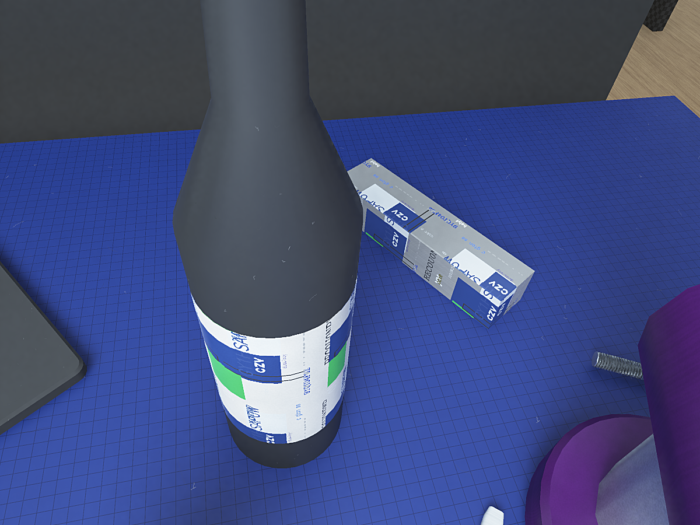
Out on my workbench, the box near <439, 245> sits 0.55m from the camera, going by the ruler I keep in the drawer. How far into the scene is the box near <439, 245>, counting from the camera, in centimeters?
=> 55
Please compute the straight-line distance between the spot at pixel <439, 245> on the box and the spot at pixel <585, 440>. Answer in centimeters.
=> 22.9
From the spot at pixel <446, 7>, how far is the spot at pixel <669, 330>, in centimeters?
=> 71.6
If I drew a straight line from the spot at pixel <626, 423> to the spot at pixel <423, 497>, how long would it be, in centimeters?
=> 18.1
